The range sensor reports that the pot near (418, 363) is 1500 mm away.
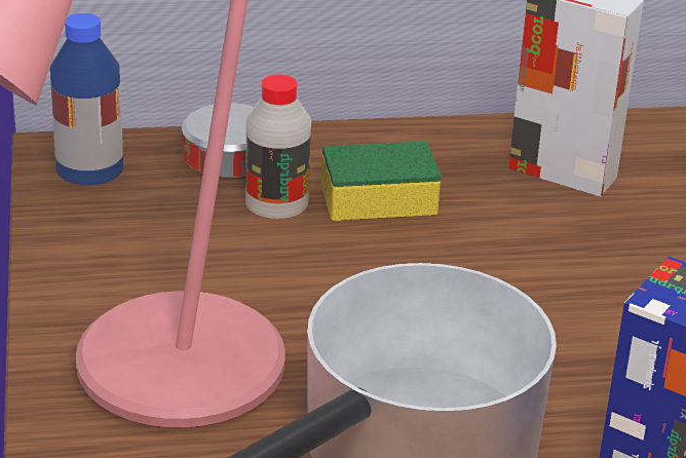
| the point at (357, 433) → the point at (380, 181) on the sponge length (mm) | 423 |
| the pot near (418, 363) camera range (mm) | 1500 |
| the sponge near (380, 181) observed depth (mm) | 1689 |
